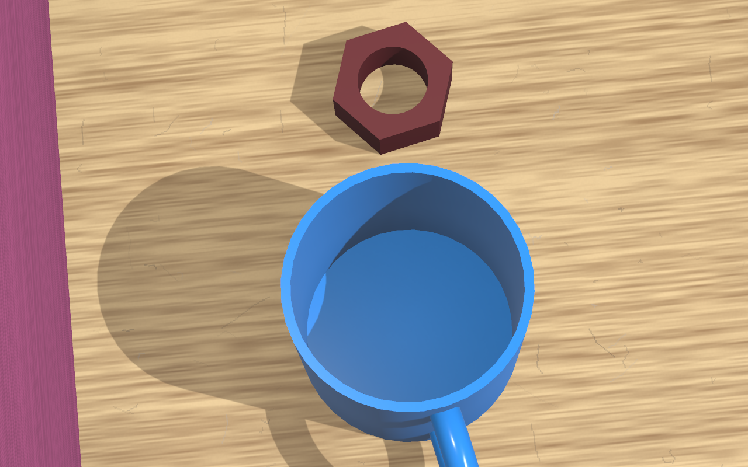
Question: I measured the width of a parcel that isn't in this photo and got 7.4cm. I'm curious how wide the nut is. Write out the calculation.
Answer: Depth ≈ 63.6 cm
Edge pixels: (338, 76), (446, 99)
Size in pixels = √((446 − 338)² + (99 − 76)²) = 110 px
Focal length ≈ 1810 px
Real size = depth × size in pixels / focal length = 63.6 × 110 / 1810 = 3.9 cm
